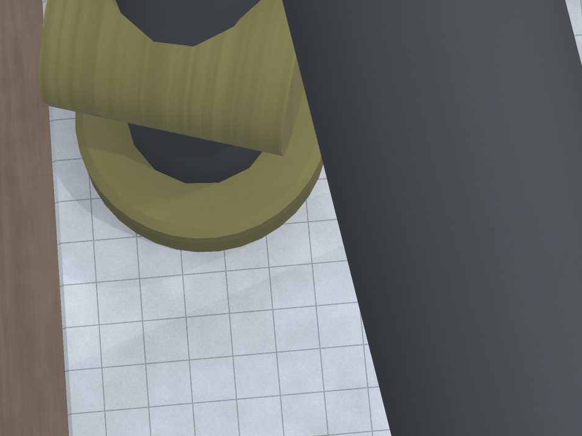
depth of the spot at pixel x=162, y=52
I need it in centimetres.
It's about 71.7 cm away.
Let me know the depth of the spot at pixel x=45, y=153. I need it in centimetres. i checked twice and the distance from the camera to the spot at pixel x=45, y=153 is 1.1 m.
It's 110 cm away.
